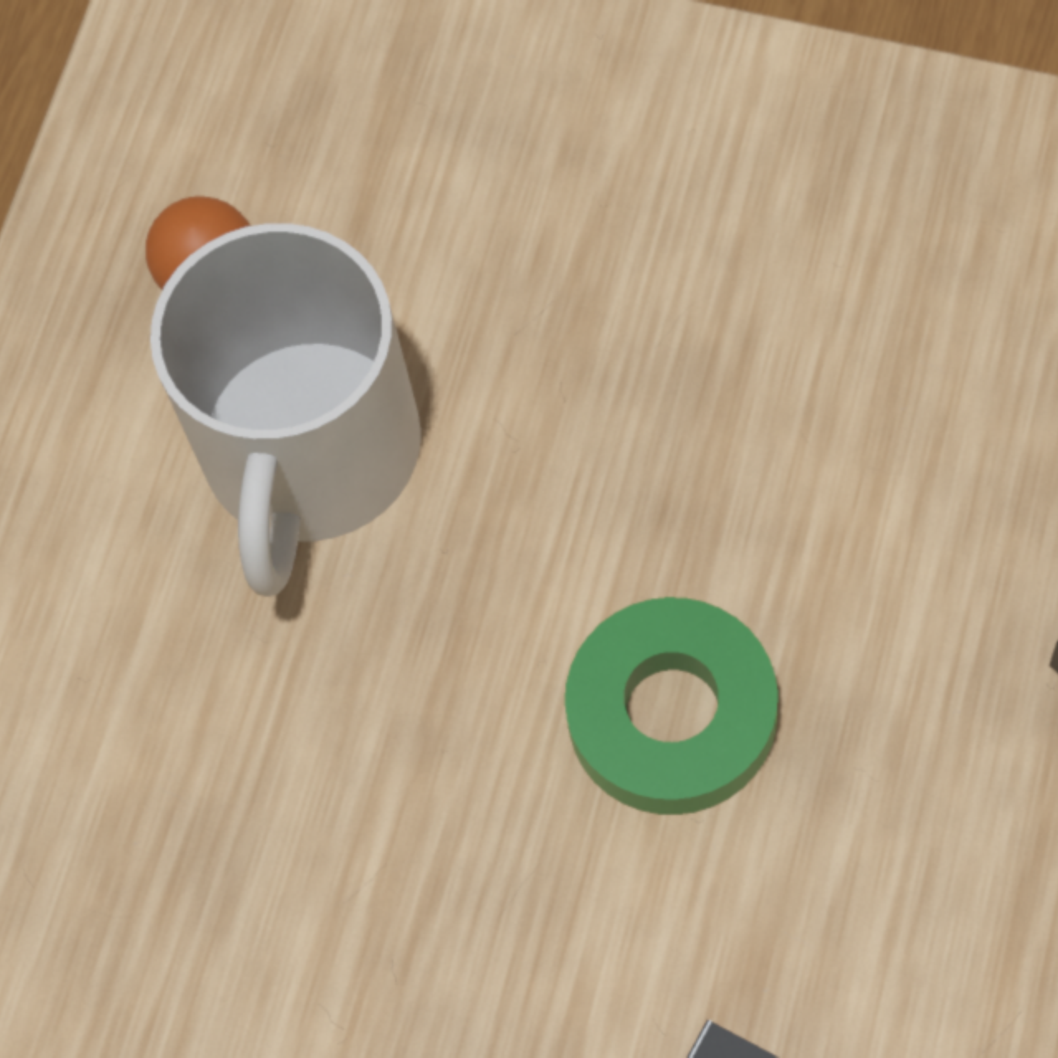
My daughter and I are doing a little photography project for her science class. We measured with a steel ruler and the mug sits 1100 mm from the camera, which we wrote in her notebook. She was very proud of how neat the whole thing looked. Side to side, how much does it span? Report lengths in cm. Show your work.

Distance = 110.0 cm (given)
Endpoints: (189, 440), (401, 350)
Apparent size = √((401 − 189)² + (440 − 350)²) = 230 px
Focal length ≈ 2700 px
Actual size = distance × apparent size ÷ focal length = 110.0 × 230 ÷ 2700 = 9.4 cm
